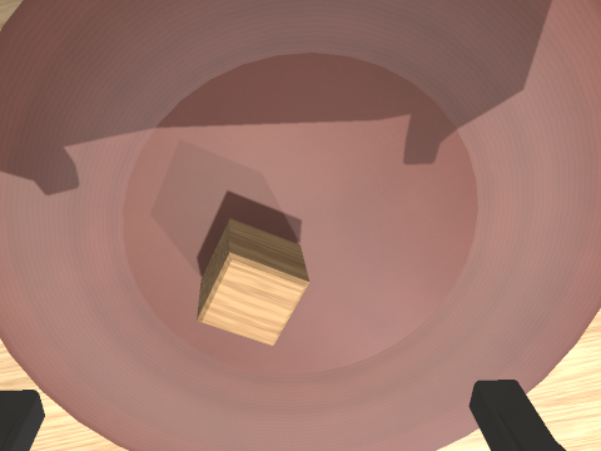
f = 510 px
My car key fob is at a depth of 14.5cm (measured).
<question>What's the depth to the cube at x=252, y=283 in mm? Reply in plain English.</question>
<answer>The z-distance from the camera to the cube at x=252, y=283 is 165 mm.</answer>
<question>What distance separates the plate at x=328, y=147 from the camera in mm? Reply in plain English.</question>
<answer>Along the camera's viewing axis, the plate at x=328, y=147 is 178 mm out.</answer>
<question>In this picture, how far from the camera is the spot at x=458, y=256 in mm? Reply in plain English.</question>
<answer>The spot at x=458, y=256 has a depth from the camera of 204 mm.</answer>
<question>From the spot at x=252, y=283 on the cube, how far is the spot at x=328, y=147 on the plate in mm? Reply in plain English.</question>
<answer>The spot at x=252, y=283 on the cube and the spot at x=328, y=147 on the plate are 54 mm apart.</answer>
